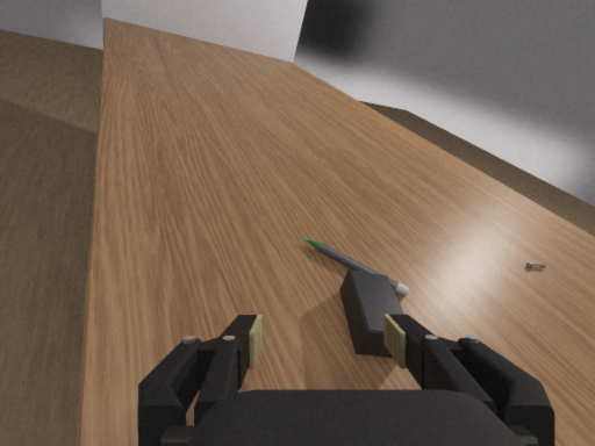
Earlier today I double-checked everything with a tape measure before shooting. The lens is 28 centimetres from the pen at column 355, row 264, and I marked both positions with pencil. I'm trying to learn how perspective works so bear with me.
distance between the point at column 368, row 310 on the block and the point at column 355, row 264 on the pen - 7 centimetres
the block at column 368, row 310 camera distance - 21 centimetres
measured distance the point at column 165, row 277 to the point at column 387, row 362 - 16 centimetres
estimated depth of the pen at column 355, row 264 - 28 centimetres
